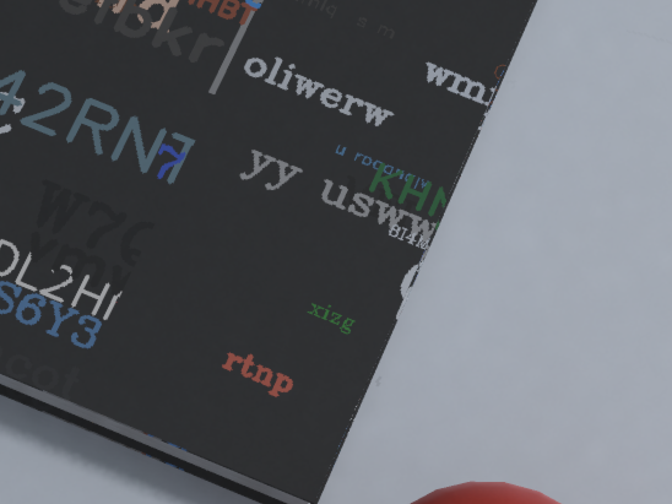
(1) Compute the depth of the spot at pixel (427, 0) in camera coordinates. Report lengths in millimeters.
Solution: Around 692 millimeters.
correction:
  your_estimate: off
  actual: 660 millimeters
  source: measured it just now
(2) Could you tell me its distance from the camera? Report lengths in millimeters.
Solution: 660 millimeters.
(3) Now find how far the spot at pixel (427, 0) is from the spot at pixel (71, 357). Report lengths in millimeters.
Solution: Around 117 millimeters.
